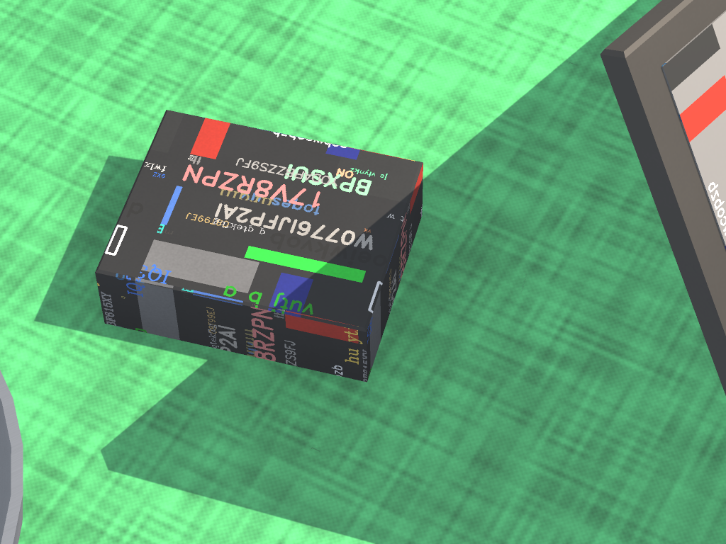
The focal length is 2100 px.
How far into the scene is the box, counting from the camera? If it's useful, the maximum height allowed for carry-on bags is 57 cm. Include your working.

True size ≈ 8.7 cm
Endpoints: (122, 211), (402, 273)
Size in the image = √((402 - 122)² + (273 - 211)²) = 287 px
Distance from the camera = focal length × true size / size in the image = 2100 × 8.7 / 287 = 63.7 cm
